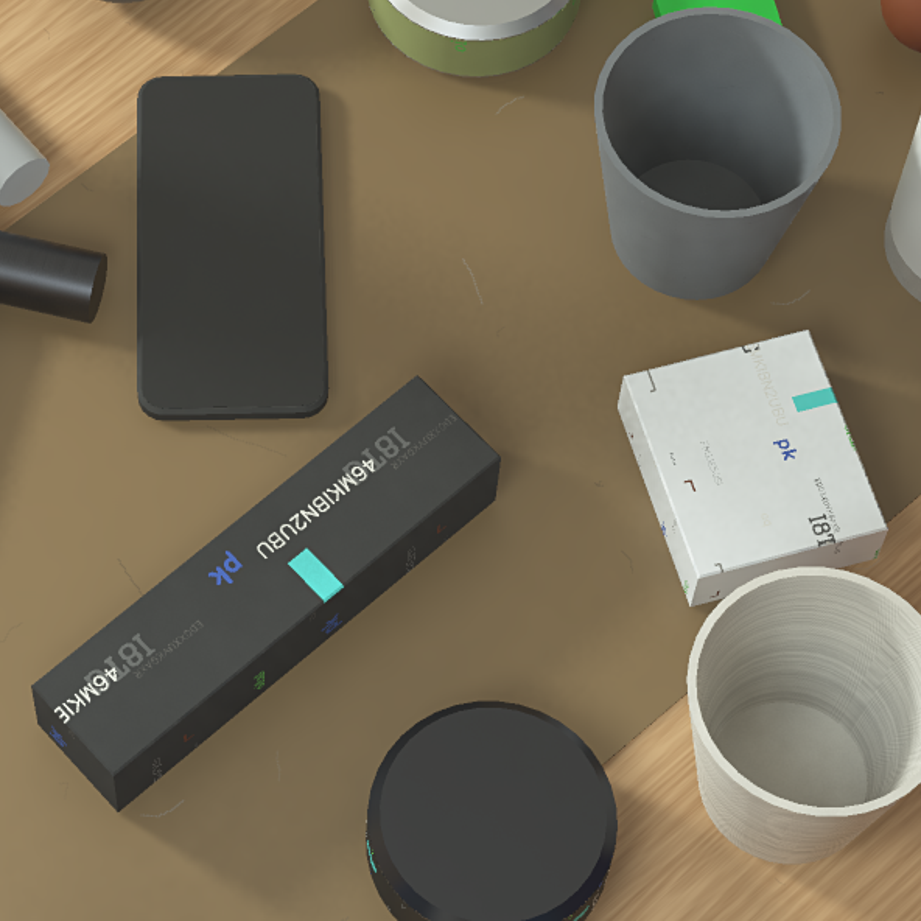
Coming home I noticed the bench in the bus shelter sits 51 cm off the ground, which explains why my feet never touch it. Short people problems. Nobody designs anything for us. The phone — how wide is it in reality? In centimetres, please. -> 7.1cm
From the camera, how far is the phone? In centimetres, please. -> 127.8cm
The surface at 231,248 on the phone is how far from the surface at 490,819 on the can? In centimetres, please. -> 25.4cm
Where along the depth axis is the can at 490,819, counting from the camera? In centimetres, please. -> 114.3cm
